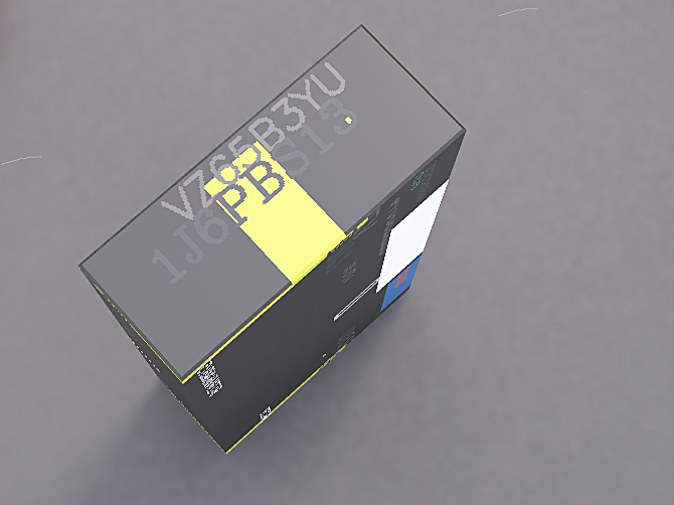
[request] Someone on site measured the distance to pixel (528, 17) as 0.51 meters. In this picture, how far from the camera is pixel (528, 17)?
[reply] Based on your figure, 0.51 meters.
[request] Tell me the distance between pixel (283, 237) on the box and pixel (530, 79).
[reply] I get 0.227 meters.
